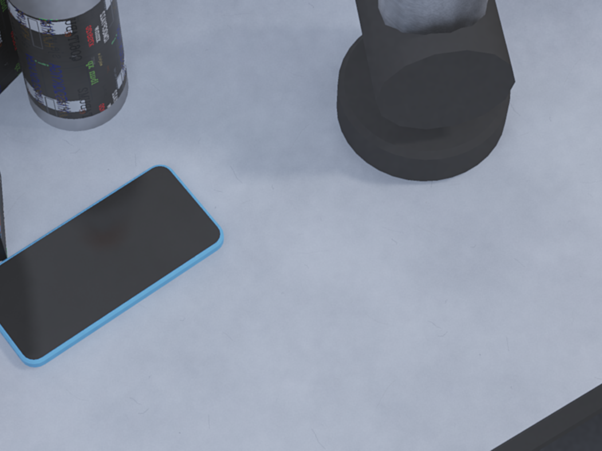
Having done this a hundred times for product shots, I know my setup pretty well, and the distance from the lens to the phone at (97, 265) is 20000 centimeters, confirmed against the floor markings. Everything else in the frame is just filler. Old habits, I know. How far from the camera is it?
About 109.5 centimeters, going by the photo. Is 20000 centimeters a typo?
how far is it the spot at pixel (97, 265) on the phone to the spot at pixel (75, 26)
Approx. 14.9 centimeters
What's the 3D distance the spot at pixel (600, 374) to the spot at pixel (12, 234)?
Approx. 37.4 centimeters
